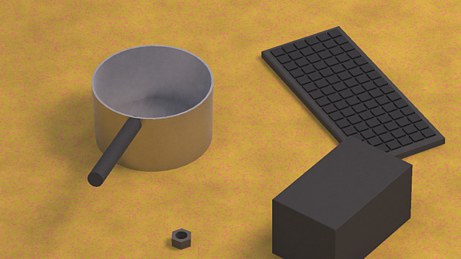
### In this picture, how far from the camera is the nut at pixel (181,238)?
~14.5ft

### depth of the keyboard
~15.2ft

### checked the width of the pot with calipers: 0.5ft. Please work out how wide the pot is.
0.5ft

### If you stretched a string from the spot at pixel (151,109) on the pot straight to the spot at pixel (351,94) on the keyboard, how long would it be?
~0.9ft

